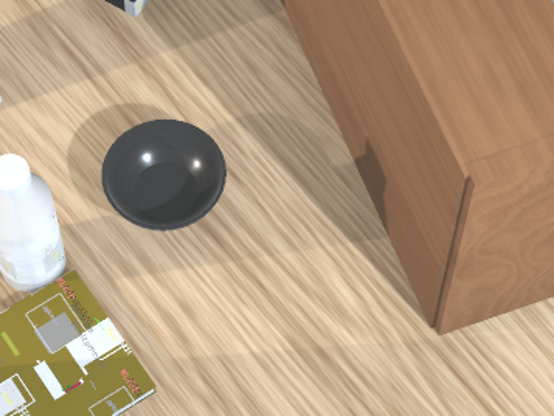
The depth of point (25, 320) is 4.4 ft.
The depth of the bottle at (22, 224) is 4.1 ft.
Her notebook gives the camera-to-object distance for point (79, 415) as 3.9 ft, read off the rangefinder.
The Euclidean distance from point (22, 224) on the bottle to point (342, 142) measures 0.9 ft.
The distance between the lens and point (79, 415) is 3.9 ft.
